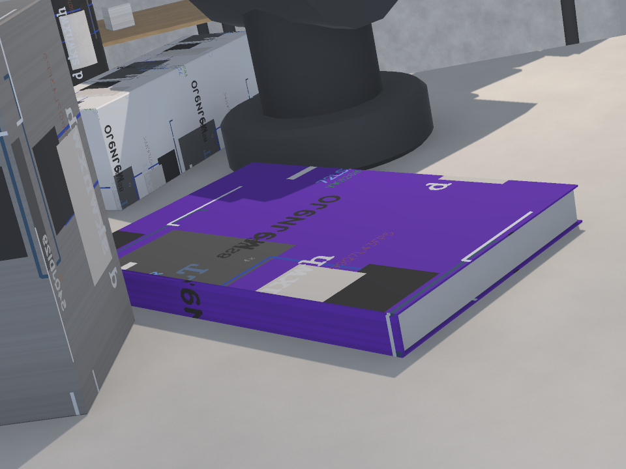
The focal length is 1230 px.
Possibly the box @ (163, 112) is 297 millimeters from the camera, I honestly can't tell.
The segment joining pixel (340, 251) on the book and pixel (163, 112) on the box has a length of 275 millimeters.
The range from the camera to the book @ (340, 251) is 601 millimeters.
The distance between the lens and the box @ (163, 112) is 834 millimeters.
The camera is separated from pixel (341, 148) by 773 millimeters.
